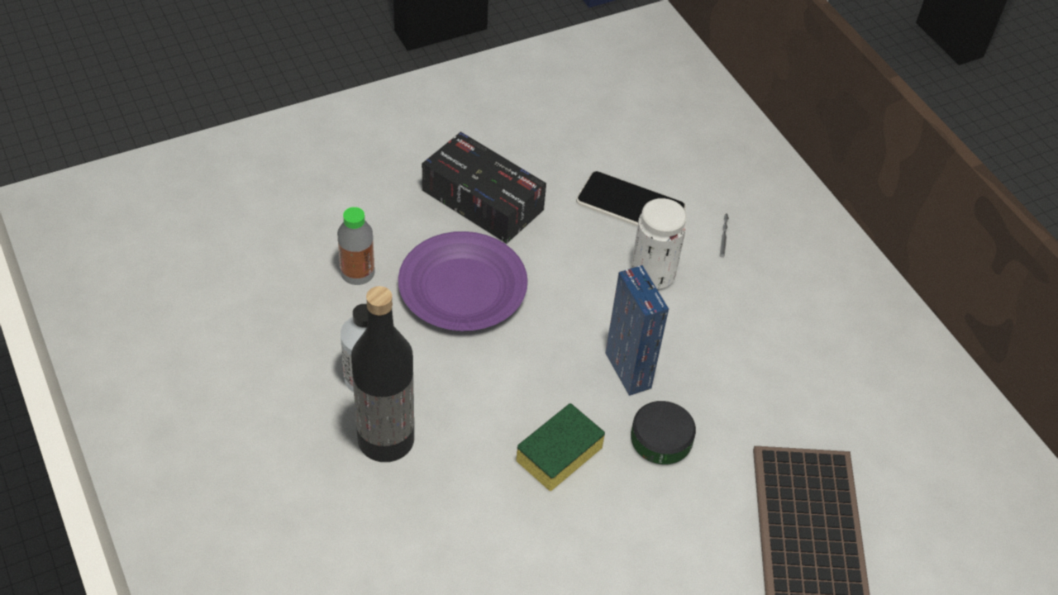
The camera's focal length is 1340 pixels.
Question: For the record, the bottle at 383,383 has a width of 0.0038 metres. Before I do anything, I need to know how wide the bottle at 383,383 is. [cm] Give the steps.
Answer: 0.0038 metres can't be right, so I'll go by the picture.
Depth ≈ 164.7 cm
Edges: (352, 375), (413, 373)
Span in pixels = sqrt((413 - 352)^2 + (375 - 373)^2) = 61 px
True span = depth * span in pixels / focal length = 164.7 * 61 / 1340 = 7.5 cm
